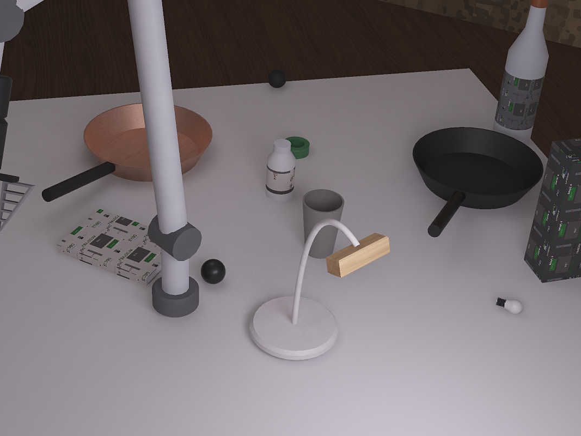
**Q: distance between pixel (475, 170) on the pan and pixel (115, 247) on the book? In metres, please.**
approx 0.71 metres

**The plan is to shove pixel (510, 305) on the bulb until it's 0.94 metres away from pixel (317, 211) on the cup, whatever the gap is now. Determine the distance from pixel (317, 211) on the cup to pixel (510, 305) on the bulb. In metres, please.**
Around 0.33 metres, point to point.

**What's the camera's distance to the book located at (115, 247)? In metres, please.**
It's 1.59 metres away.

